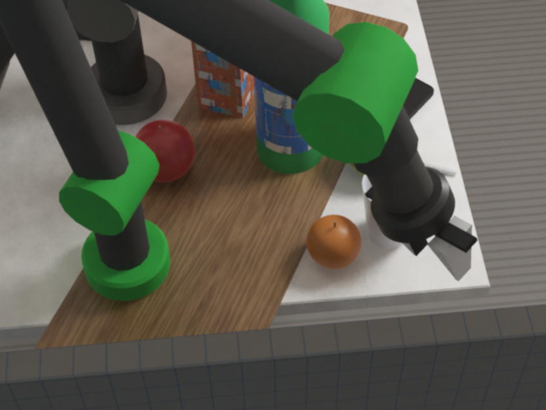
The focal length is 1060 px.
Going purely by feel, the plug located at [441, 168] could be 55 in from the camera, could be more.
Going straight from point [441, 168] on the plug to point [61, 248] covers 19.1 in.
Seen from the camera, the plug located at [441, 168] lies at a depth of 53.2 in.
